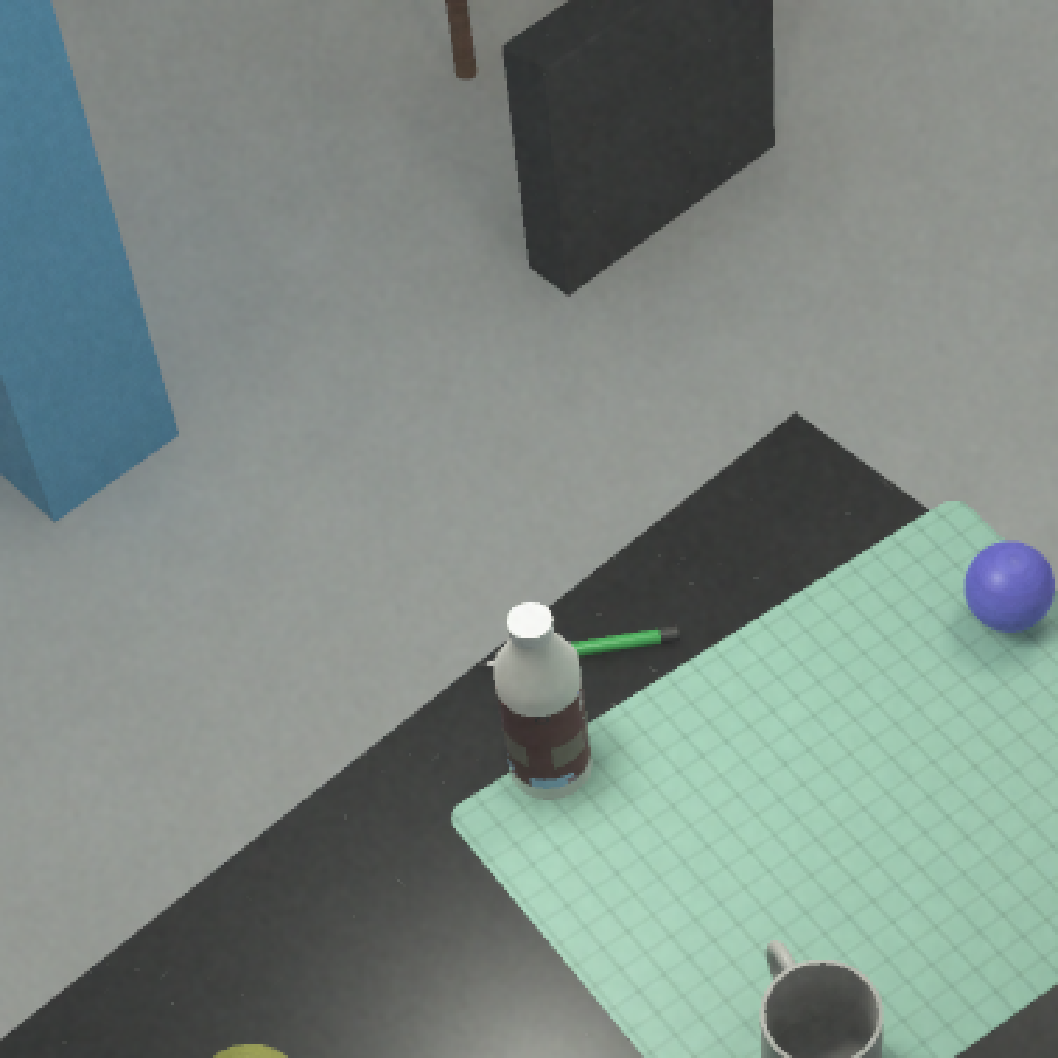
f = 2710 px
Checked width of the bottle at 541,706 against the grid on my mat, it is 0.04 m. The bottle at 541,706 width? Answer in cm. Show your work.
Real span ≈ 4.0 cm (from the question)
Answer: 4.0 cm
